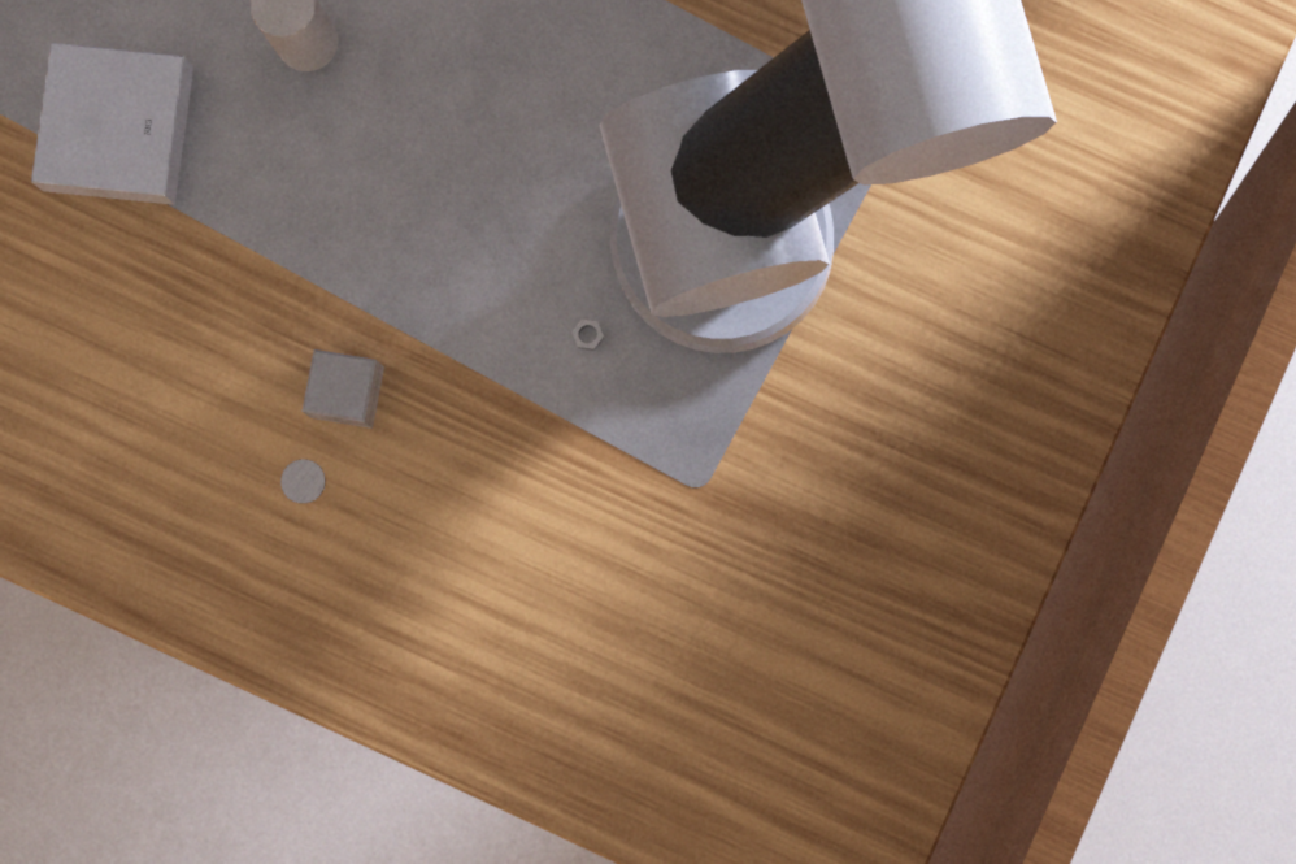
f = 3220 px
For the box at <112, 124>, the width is 0.08 m.
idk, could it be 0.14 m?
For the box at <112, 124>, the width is 0.08 m.
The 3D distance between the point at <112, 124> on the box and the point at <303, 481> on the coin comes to 0.23 m.
